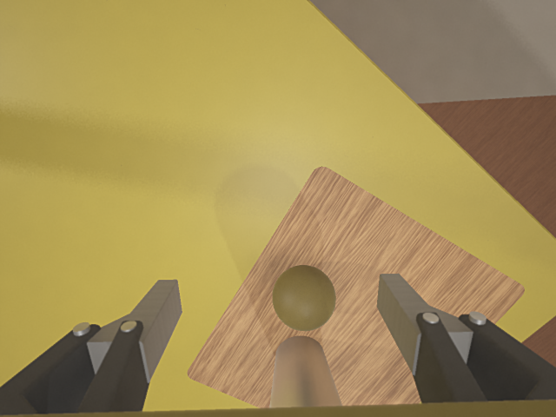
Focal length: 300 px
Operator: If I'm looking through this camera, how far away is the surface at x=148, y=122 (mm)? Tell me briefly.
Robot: Roughly 247 mm.
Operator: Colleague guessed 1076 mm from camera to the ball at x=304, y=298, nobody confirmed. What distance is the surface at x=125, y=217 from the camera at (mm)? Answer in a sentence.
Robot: The camera is 272 mm from the surface at x=125, y=217.
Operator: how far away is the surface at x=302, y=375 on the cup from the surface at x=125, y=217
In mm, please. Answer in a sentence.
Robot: My estimate is 212 mm.
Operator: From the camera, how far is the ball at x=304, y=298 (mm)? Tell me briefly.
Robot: Estimated at 240 mm.
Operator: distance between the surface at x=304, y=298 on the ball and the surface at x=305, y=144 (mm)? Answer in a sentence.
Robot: That's roughly 127 mm.
